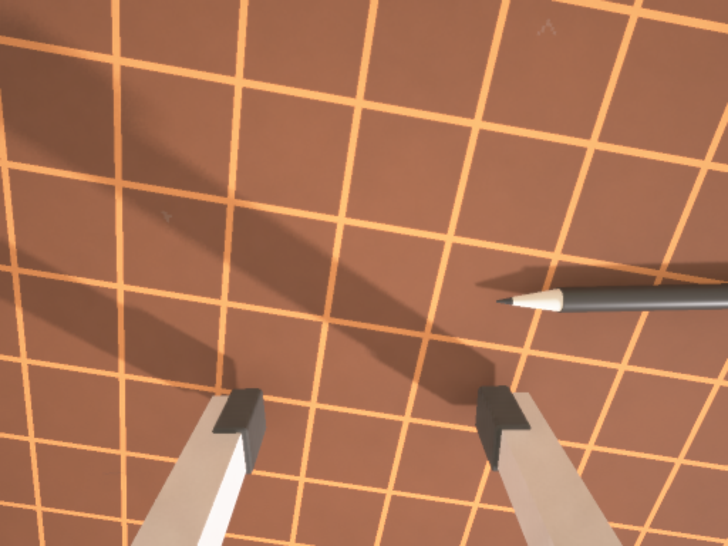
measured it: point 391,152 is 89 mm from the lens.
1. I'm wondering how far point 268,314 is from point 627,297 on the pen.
It comes to 78 mm.
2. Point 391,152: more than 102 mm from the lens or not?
nope
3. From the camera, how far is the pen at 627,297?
It's 92 mm away.
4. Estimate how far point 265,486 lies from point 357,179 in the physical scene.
Straight line: 85 mm.
